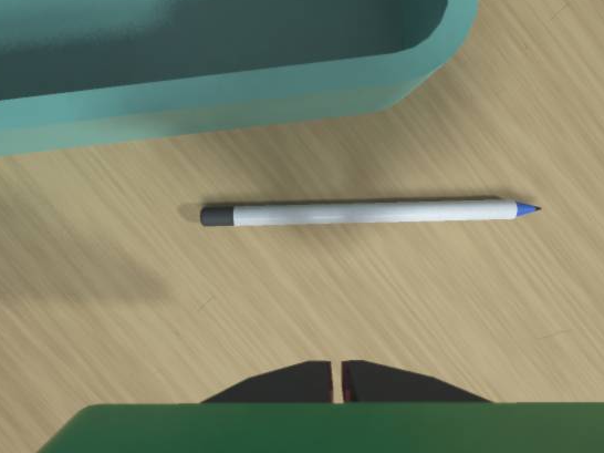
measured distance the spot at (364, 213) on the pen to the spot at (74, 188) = 0.117 metres.
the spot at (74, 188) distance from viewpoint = 0.189 metres.
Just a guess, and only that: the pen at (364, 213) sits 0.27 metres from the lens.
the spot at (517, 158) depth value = 0.184 metres.
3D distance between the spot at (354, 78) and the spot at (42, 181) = 0.138 metres.
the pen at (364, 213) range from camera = 0.18 metres.
